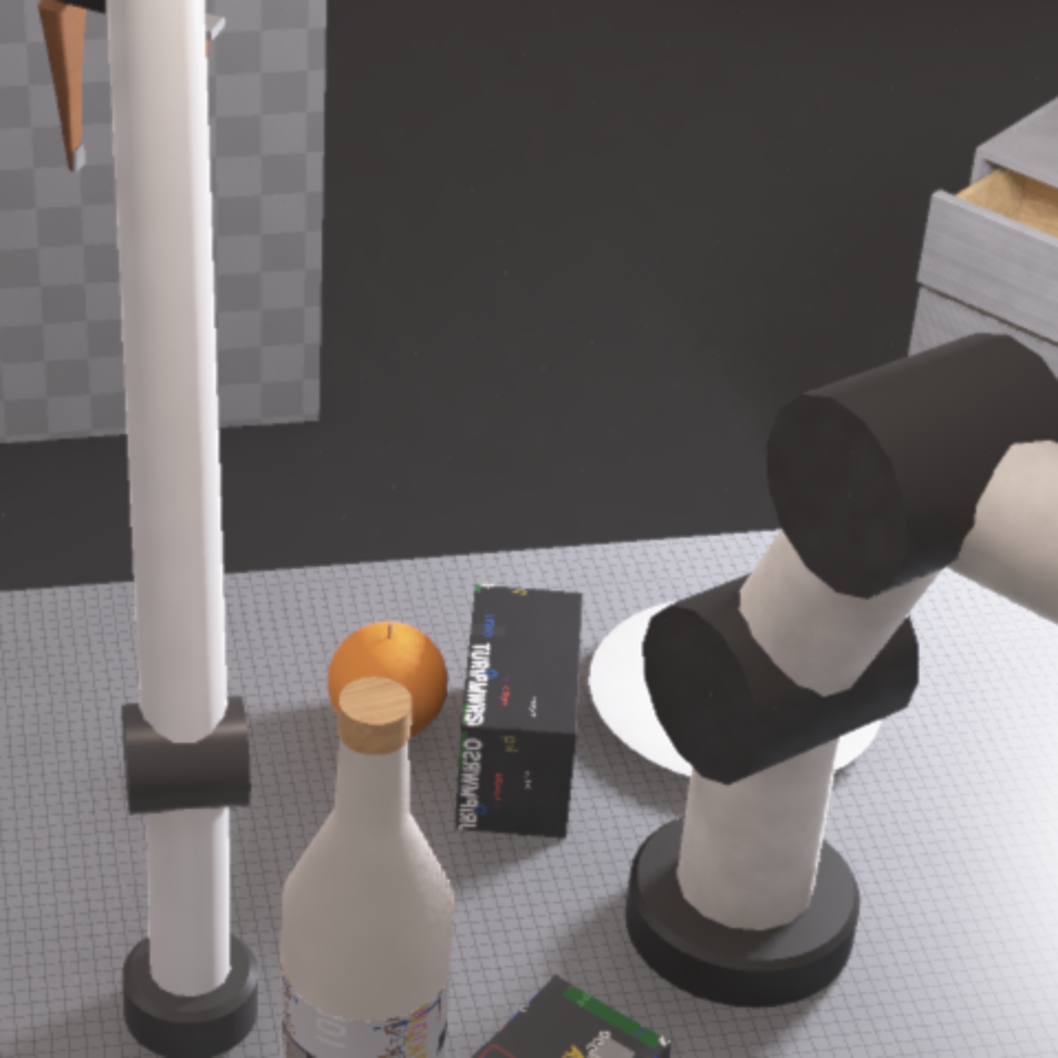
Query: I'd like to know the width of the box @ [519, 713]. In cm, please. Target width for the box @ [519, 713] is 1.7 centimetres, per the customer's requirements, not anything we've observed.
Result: 6.1 centimetres
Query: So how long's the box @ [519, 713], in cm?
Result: 14.2 centimetres
